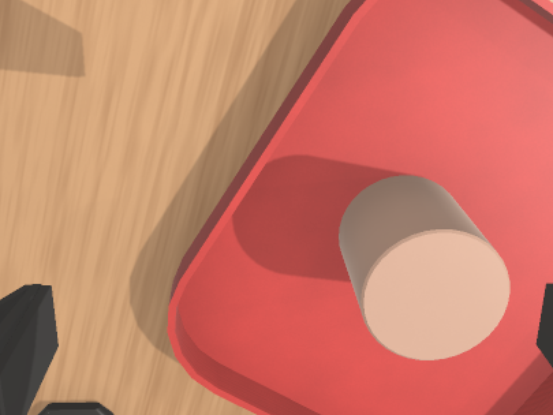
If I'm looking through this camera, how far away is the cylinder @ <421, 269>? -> 242mm
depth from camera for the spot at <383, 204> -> 268mm
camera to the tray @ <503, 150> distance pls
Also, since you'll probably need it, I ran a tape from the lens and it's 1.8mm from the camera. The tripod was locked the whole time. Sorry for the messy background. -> 1.8mm can't be right. It looks like about 287mm.
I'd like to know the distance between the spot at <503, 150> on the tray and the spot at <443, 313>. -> 79mm
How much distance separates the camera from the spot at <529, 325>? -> 319mm
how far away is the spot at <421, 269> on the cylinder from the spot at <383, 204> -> 36mm
